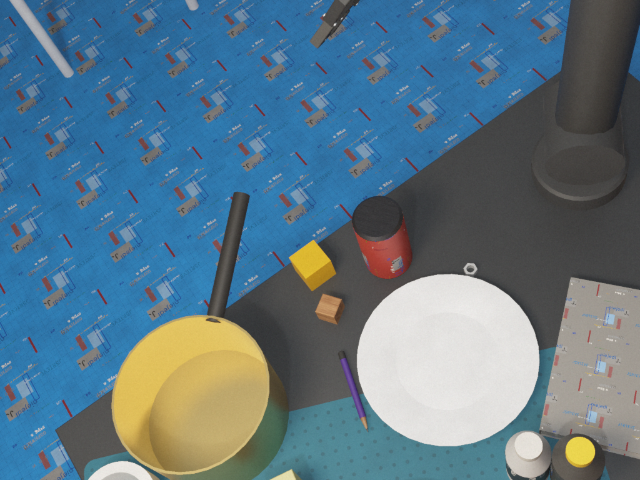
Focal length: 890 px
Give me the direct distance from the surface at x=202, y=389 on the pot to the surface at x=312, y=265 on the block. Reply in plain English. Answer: ~22.3 centimetres
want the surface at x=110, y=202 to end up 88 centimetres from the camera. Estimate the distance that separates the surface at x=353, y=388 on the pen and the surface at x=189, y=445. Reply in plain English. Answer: Just about 22.7 centimetres.
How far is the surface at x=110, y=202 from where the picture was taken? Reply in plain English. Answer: That's 217.1 centimetres.
